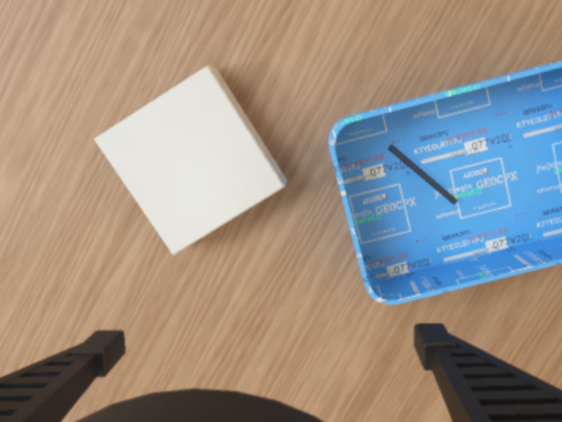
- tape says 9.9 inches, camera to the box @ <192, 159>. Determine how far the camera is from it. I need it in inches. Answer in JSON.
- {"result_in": 9.9}
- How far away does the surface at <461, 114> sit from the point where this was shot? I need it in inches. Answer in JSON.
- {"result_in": 10.1}
